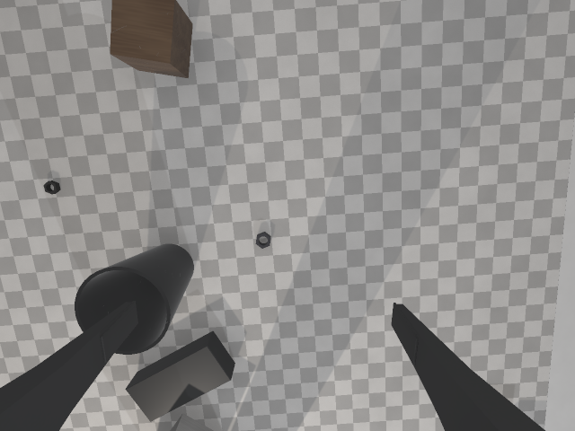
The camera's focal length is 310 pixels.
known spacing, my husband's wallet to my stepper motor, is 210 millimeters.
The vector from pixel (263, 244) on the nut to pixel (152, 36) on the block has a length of 227 millimeters.
